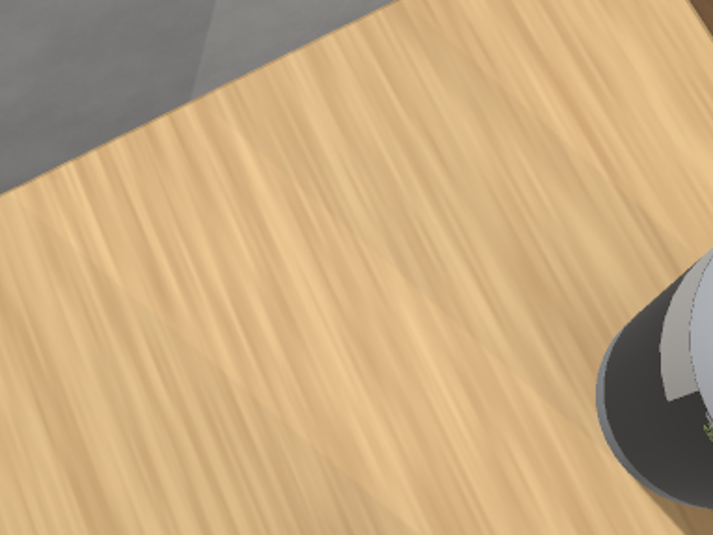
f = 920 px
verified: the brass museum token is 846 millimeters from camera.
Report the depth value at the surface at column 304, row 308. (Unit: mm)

291 millimeters.

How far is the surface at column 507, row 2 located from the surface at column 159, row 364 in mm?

164 millimeters.

